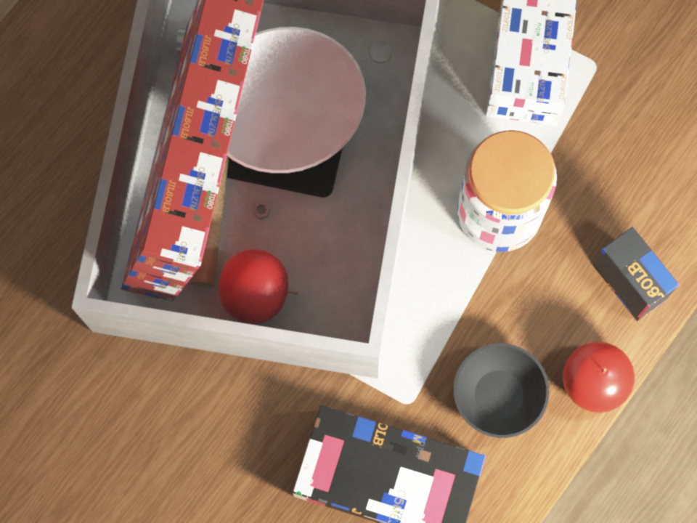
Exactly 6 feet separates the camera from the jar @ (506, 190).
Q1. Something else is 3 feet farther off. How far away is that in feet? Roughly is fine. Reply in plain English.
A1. That comes to 9 feet.

